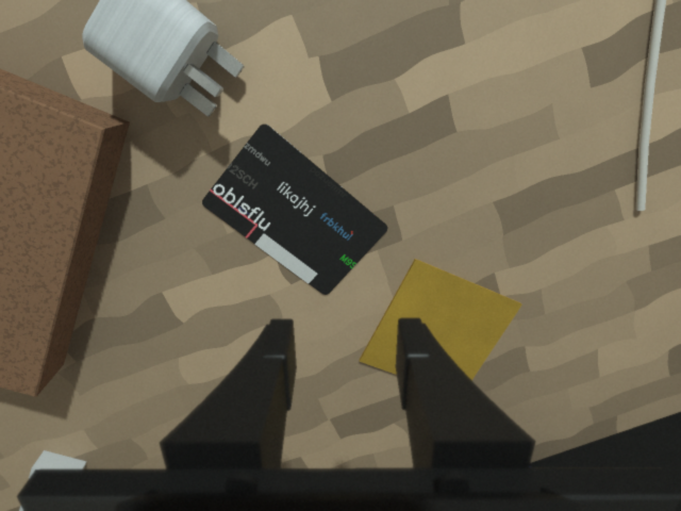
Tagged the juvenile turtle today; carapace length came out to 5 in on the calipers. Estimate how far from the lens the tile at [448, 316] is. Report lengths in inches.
10.5 in
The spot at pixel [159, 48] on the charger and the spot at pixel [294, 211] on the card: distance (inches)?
3.8 in
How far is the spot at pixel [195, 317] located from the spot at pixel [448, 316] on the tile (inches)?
5.8 in
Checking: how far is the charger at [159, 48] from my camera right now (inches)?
6.9 in
